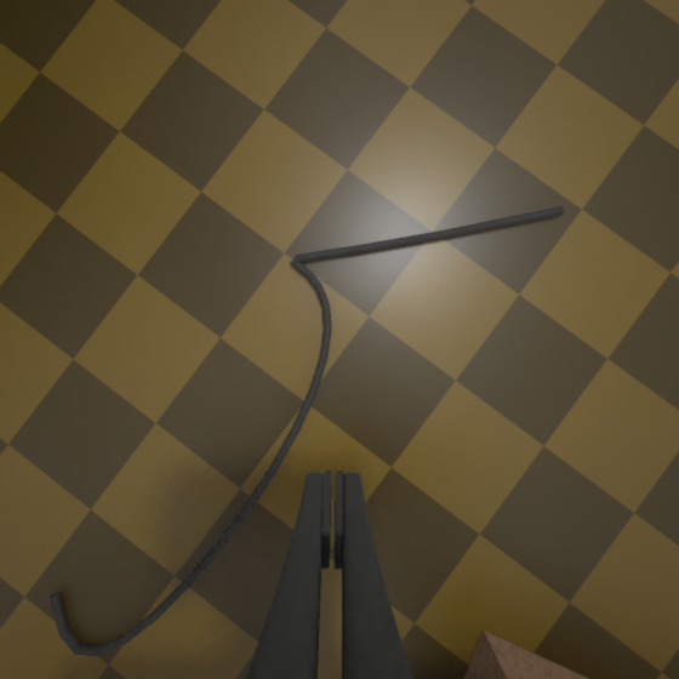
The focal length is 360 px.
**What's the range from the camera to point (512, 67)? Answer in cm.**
14.3

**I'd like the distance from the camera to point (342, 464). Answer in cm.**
13.8

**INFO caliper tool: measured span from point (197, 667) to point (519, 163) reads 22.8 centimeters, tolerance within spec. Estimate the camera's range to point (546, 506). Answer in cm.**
13.7

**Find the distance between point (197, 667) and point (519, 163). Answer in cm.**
22.8

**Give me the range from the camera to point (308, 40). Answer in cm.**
14.5

